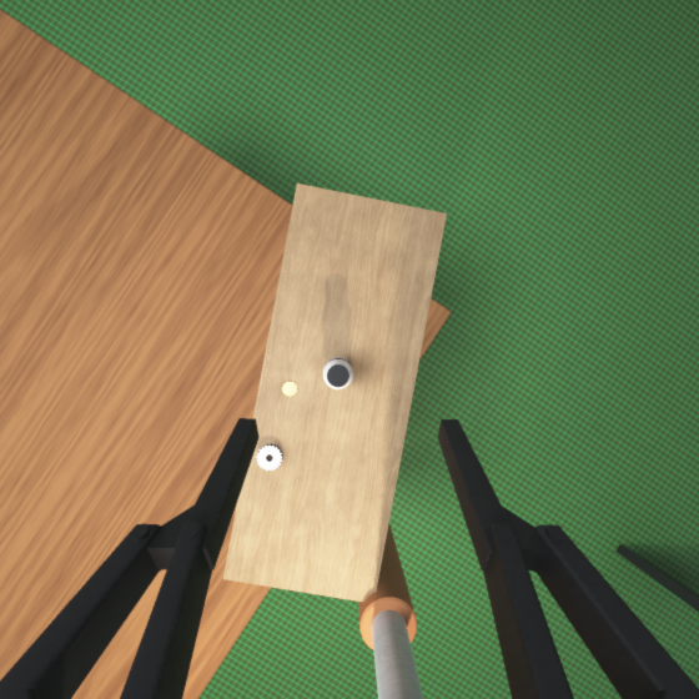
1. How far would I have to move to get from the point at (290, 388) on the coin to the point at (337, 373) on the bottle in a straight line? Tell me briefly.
4.7 inches or so.
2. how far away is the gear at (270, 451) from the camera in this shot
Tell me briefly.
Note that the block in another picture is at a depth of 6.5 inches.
About 19.5 inches from the camera.
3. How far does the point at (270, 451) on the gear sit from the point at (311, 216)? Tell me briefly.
14.8 inches
